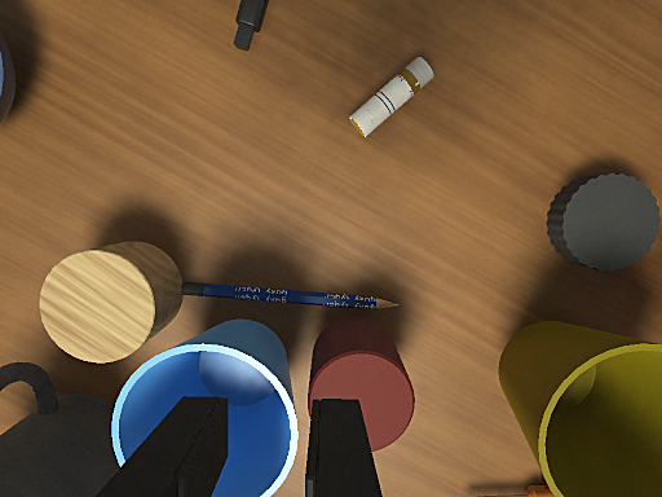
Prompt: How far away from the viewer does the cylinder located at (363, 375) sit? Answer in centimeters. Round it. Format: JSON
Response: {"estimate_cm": 21}

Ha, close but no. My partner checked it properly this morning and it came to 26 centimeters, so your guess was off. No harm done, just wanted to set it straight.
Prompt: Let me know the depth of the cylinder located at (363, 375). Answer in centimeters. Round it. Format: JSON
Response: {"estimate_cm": 26}

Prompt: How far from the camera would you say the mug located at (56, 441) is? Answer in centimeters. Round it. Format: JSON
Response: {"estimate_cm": 28}

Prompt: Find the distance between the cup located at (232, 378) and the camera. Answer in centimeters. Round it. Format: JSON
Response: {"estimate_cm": 33}

